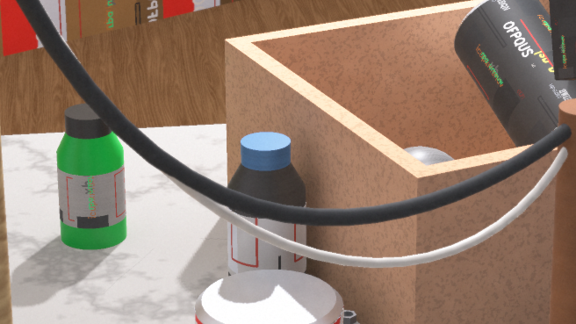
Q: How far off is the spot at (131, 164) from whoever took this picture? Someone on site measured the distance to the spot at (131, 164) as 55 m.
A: I think there's been a mix-up: it looks like 55 inches, not 55 m.
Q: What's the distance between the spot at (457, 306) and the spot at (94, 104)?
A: 17 inches
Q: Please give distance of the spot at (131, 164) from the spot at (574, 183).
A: 22 inches
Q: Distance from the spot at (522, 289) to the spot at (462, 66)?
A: 11 inches
